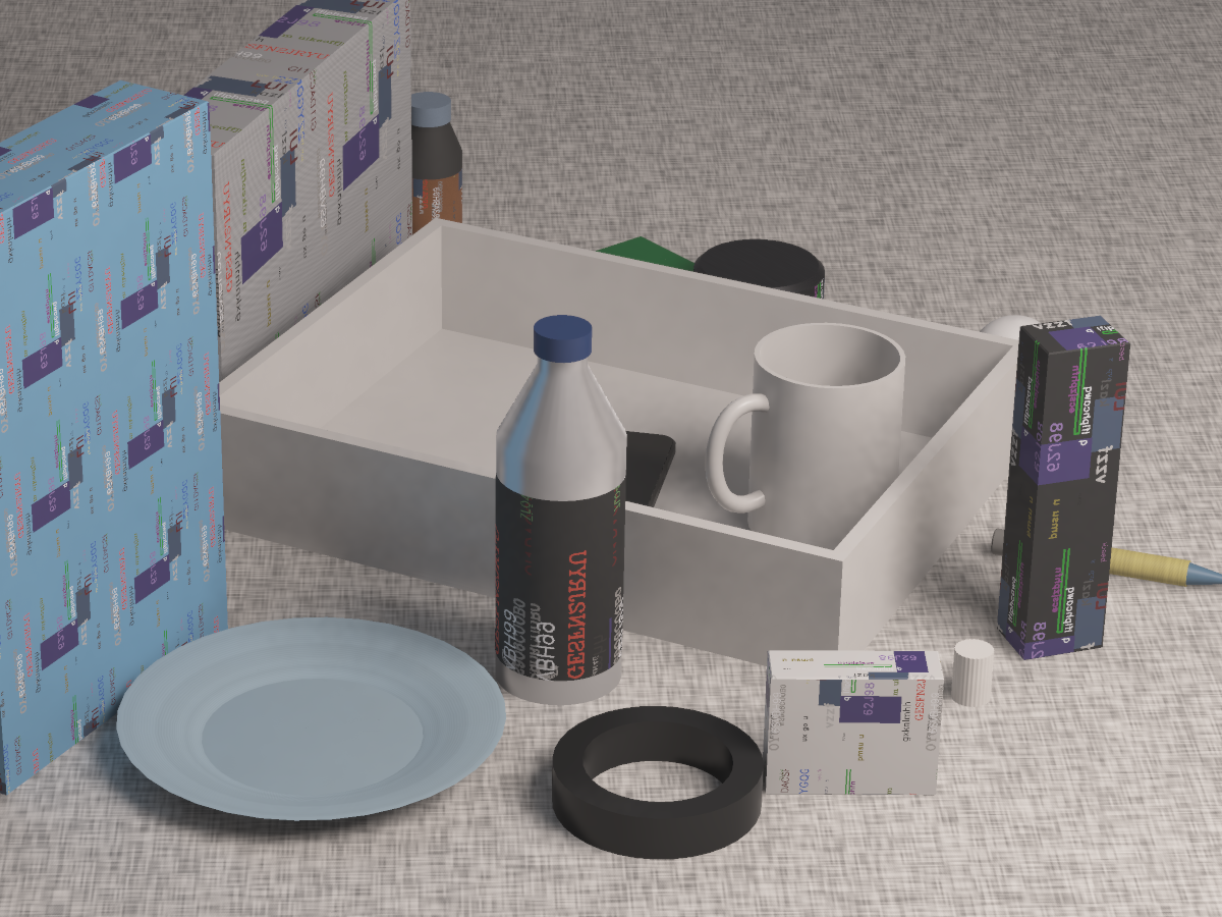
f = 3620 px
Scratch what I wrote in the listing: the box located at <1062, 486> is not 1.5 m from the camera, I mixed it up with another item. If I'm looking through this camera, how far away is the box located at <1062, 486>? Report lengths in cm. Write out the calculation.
Real size ≈ 5.7 cm
Endpoints: (1008, 483), (1116, 492)
Apparent size = √((1116 - 1008)² + (492 - 483)²) = 108 px
Depth = focal length · real size / apparent size = 3620 · 5.7 / 108 = 191.1 cm
